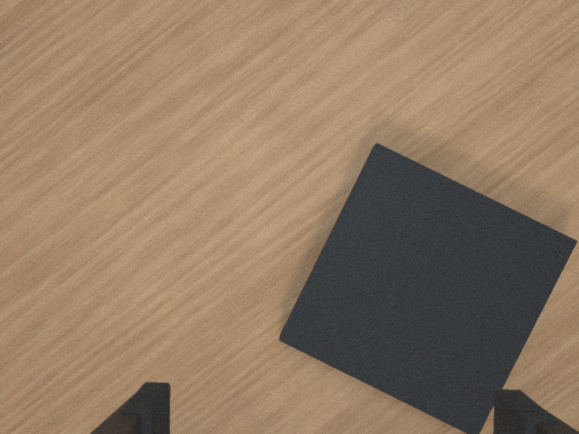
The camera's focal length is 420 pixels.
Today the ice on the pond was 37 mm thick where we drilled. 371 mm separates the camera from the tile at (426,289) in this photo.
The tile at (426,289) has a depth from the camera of 371 mm.
